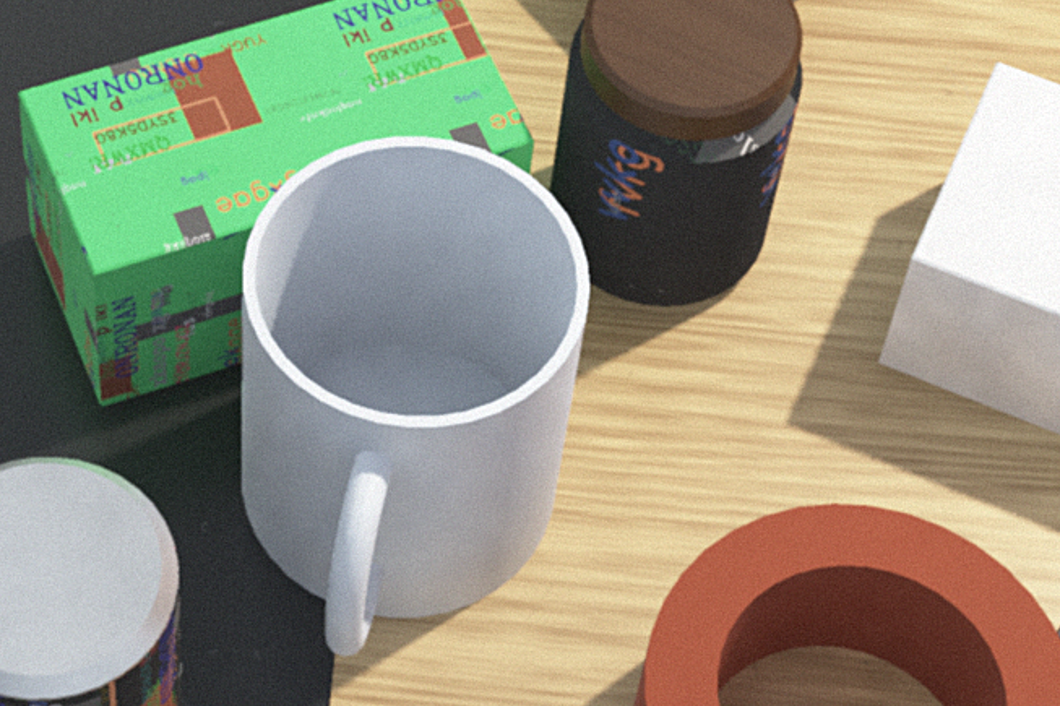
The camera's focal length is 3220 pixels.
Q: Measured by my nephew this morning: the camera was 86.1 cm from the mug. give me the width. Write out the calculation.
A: Depth = 86.1 cm (as stated)
Endpoints: (242, 396), (572, 396)
Size in pixels = 572 − 242 = 330 px
Actual size = depth × size in pixels ÷ focal length = 86.1 × 330 ÷ 3220 = 8.8 cm
